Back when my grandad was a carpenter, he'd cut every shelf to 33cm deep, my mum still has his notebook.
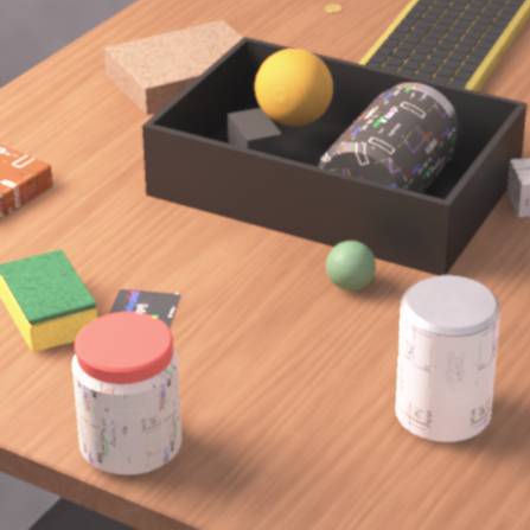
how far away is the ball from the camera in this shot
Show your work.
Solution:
Actual size ~ 4.1 cm
Edges: (326, 265), (375, 265)
Apparent size = 375 - 326 = 49 px
Focal length ~ 1640 px
Depth = focal length * actual size / apparent size = 1640 * 4.1 / 49 = 137.2 cm
